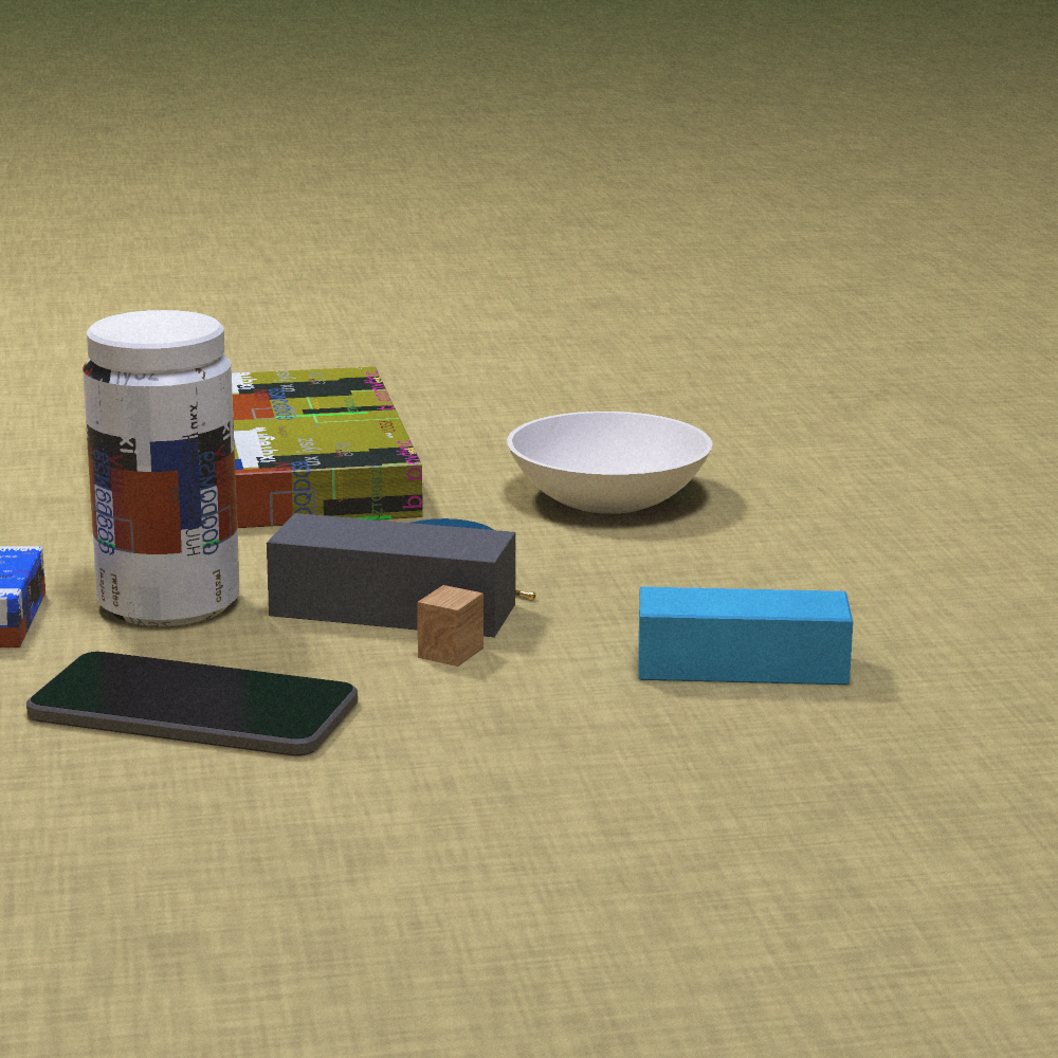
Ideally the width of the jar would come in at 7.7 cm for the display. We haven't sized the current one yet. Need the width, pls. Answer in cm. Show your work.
Distance from the camera ≈ 115.6 cm
Opposite edges: (89, 470), (234, 465)
Apparent span = √((234 - 89)² + (470 - 465)²) = 145 px
Focal length ≈ 2320 px
True span = distance from the camera · apparent span / focal length = 115.6 · 145 / 2320 = 7.2 cm
